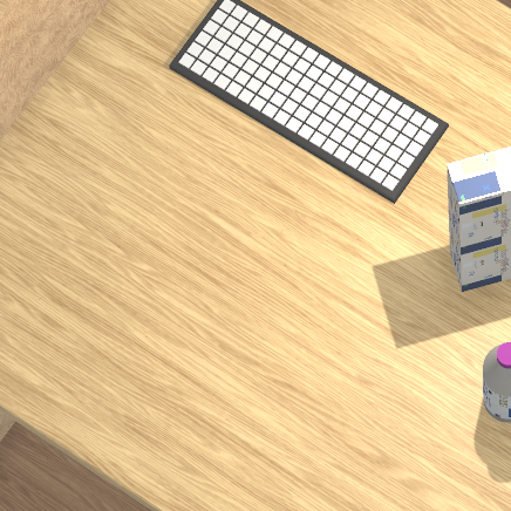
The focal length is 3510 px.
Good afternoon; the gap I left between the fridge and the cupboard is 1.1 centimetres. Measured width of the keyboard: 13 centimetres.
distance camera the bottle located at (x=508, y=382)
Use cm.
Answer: about 440 centimetres
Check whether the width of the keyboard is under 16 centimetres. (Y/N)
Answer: Y
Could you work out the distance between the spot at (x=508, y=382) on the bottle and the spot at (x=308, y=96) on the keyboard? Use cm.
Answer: about 53 centimetres
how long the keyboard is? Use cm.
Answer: about 36 centimetres
